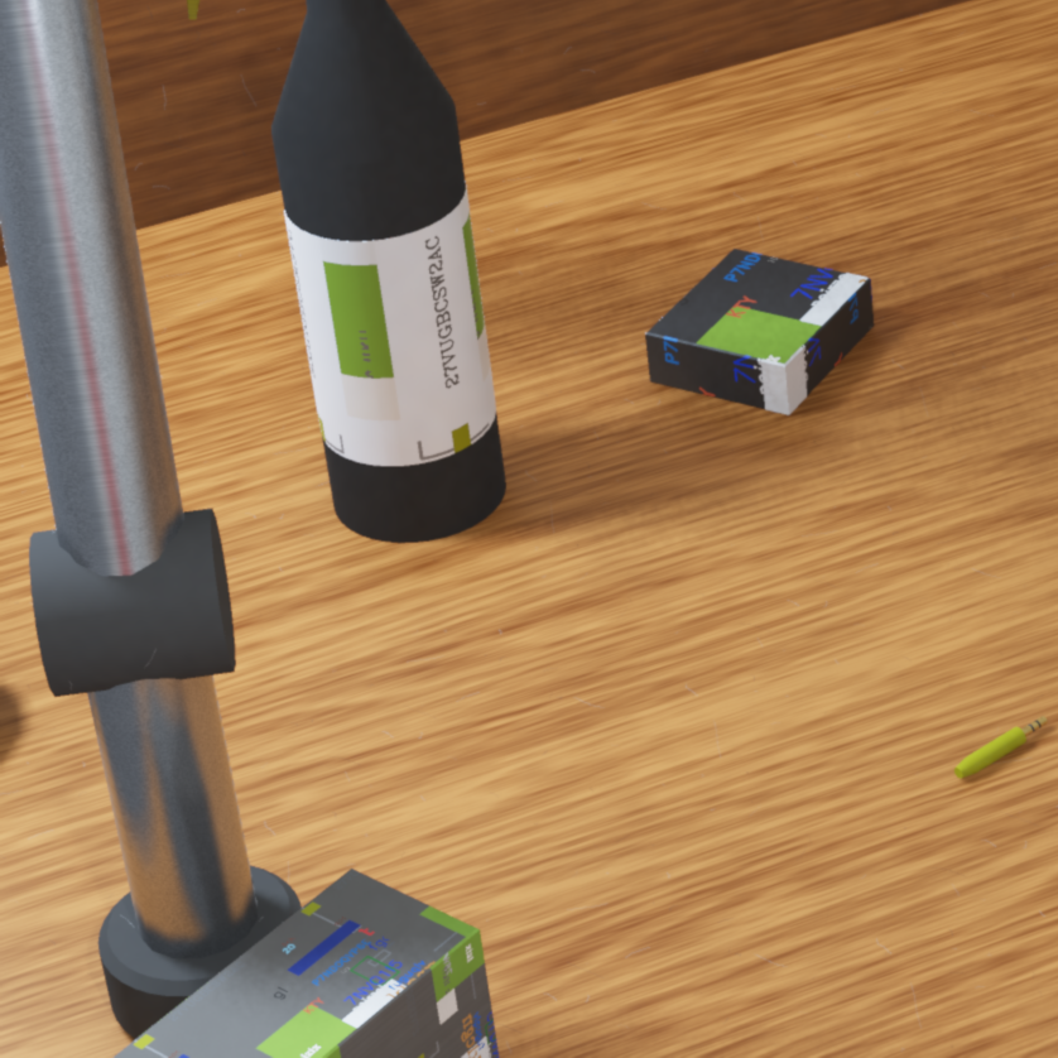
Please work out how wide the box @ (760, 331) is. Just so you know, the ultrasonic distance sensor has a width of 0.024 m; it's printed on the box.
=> 0.08 m.
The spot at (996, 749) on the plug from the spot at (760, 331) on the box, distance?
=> 0.3 m.
